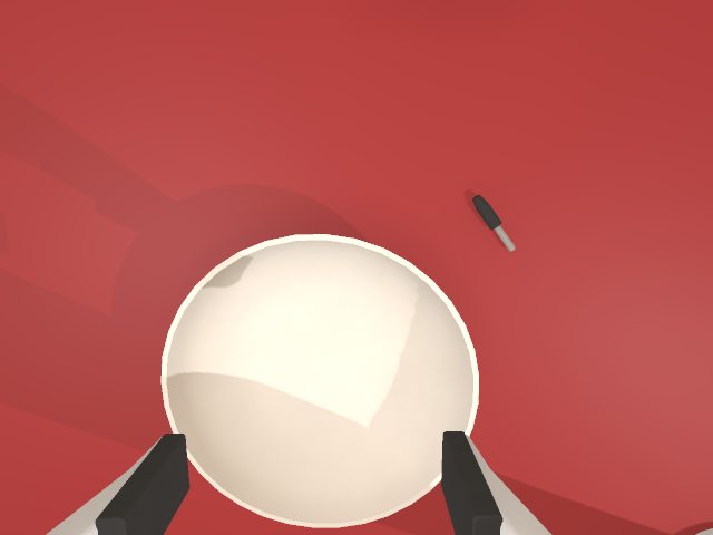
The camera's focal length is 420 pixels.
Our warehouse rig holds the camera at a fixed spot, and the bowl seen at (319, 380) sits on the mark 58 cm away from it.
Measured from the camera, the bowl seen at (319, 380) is 58 cm away.
